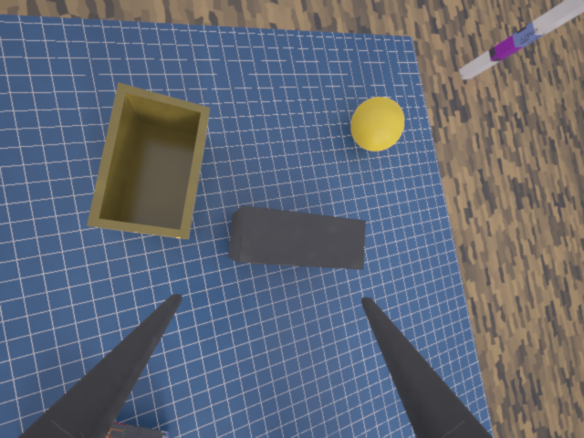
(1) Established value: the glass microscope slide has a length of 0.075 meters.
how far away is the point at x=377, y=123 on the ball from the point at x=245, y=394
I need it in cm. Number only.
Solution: 29.2
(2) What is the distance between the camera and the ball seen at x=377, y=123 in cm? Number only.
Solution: 28
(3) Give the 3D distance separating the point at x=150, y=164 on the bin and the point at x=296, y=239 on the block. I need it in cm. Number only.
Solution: 14.8
